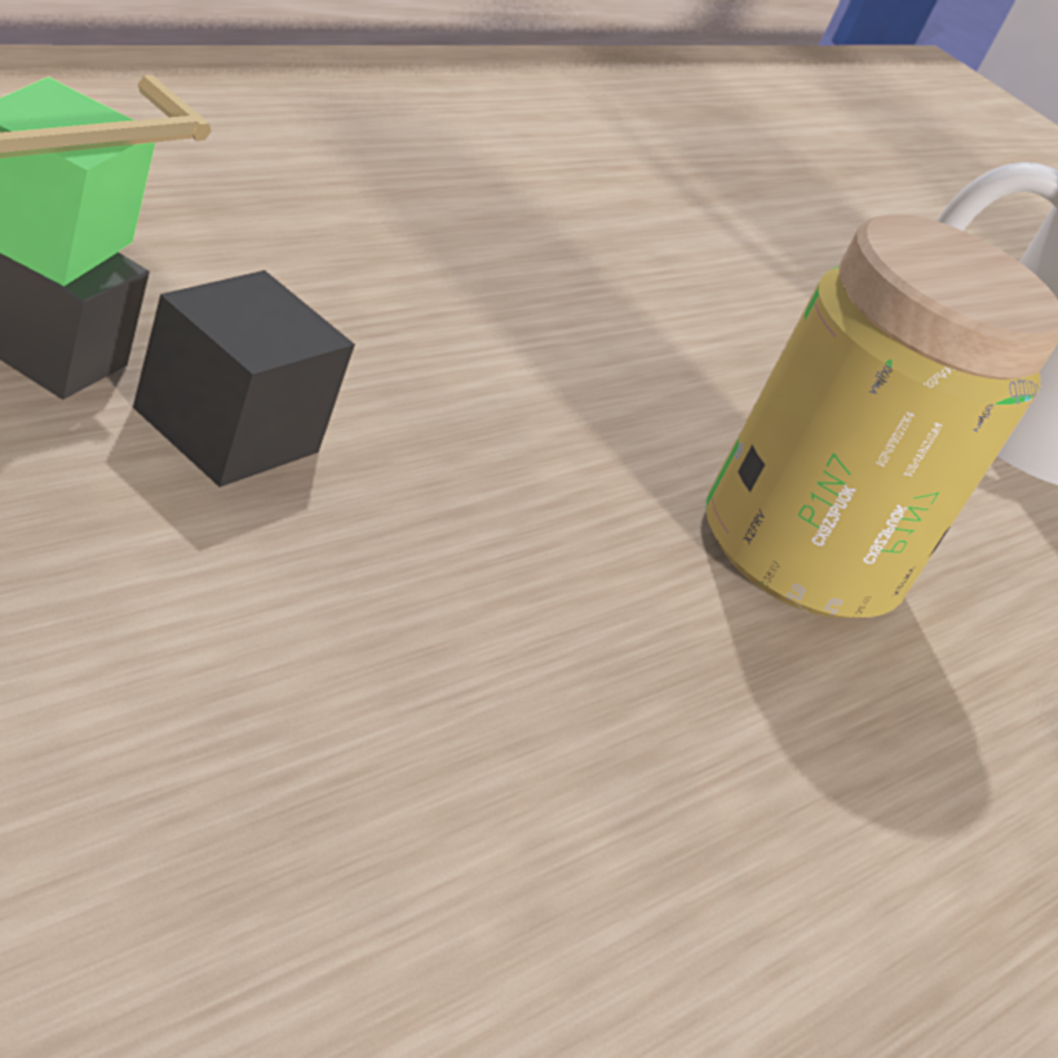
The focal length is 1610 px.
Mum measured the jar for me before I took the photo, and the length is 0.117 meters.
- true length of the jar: 0.117 meters
